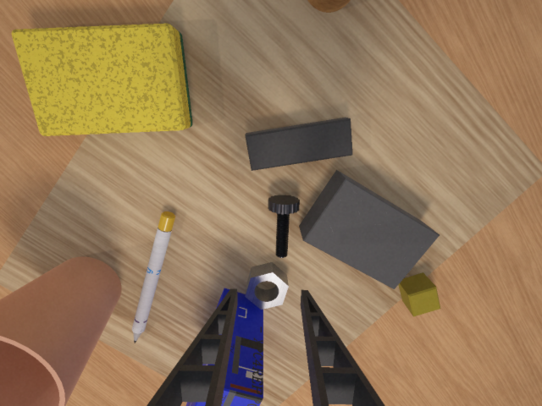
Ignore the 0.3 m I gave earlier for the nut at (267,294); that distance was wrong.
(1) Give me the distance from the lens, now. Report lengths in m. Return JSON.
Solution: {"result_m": 0.257}
